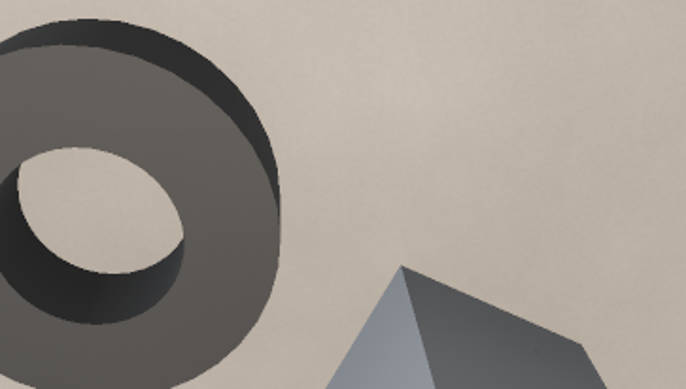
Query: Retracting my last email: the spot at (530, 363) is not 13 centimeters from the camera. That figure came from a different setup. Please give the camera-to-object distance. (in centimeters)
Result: about 15 centimeters
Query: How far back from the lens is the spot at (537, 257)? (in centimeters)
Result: about 17 centimeters
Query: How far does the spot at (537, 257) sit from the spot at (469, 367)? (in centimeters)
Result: about 4 centimeters
